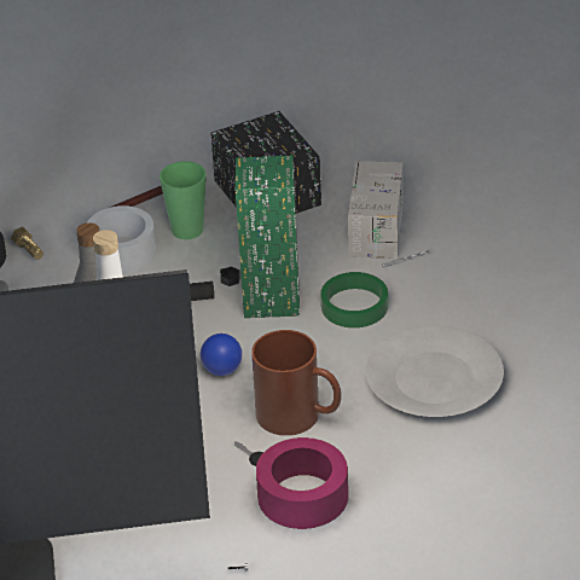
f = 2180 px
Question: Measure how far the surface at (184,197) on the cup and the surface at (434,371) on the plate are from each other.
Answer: That's roughly 46 centimeters.

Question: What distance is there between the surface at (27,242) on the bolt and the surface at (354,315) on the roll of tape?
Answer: It comes to 50 centimeters.

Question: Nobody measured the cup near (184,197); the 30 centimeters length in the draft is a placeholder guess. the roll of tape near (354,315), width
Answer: I'd estimate 9 centimeters.

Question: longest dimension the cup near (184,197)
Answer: Roughly 11 centimeters at its longest.

